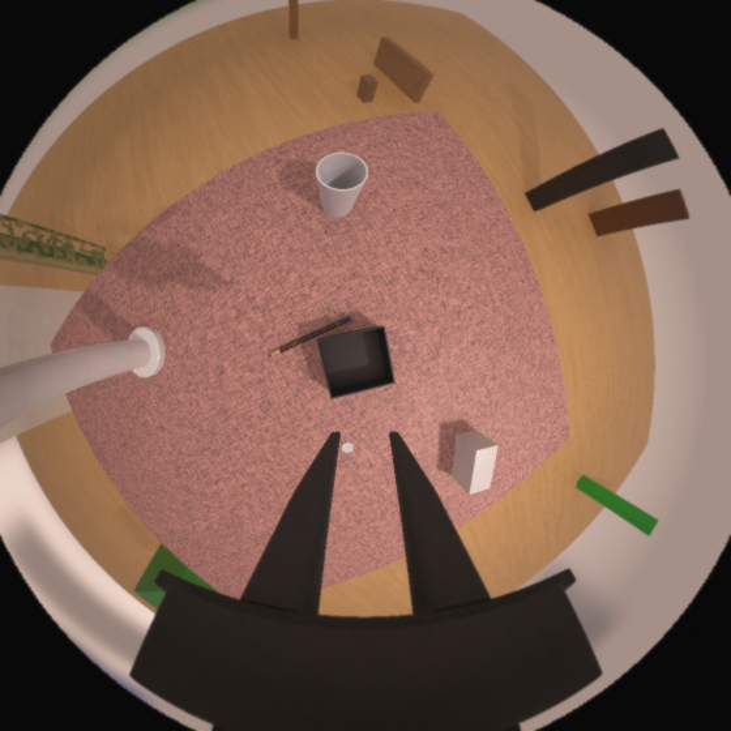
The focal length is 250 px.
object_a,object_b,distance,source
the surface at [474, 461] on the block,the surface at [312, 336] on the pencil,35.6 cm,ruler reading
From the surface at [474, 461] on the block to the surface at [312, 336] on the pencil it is 35.6 cm.
